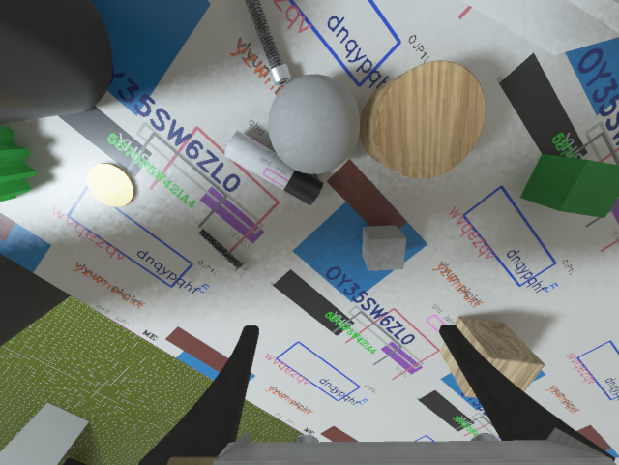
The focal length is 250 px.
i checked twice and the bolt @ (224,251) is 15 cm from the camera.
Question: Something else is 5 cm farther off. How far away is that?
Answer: That would be 20 cm.

